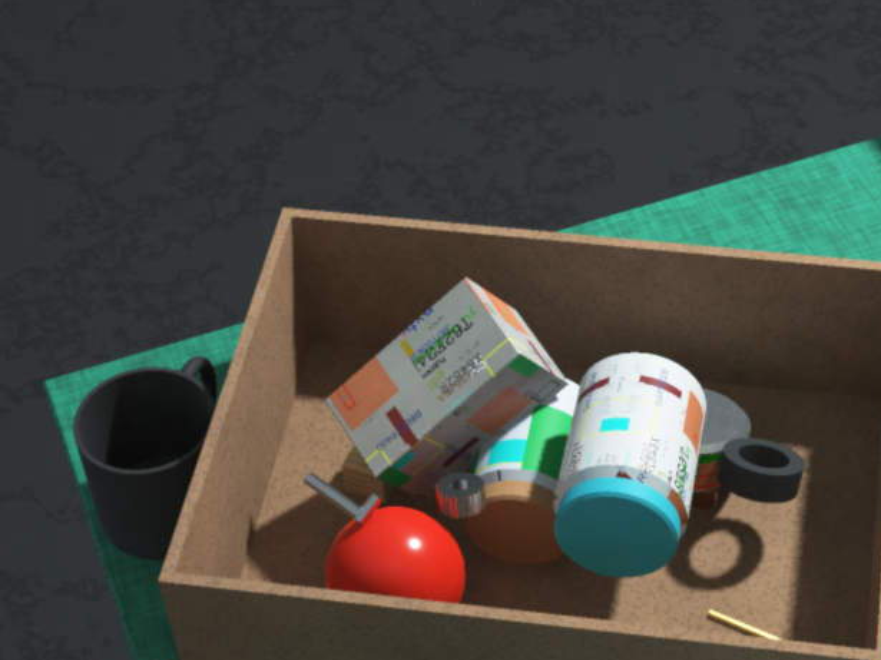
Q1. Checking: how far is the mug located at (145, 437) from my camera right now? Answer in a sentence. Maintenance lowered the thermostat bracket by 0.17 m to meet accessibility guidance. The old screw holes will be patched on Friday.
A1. Relative to the camera, the mug located at (145, 437) sits at a depth of 1.36 m.

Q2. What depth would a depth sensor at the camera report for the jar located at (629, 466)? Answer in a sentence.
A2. The distance from the camera to the jar located at (629, 466) is 1.181 m.

